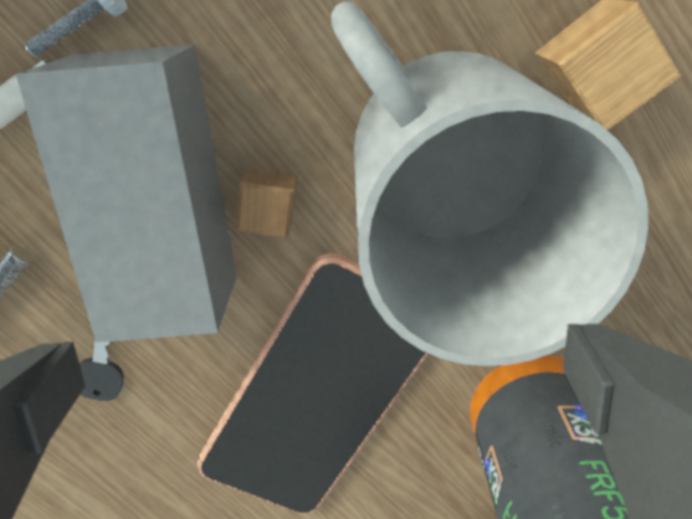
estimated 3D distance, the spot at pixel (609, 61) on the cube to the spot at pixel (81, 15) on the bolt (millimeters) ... 197
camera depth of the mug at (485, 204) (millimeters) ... 278
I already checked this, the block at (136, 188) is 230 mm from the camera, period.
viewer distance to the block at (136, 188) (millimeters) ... 230
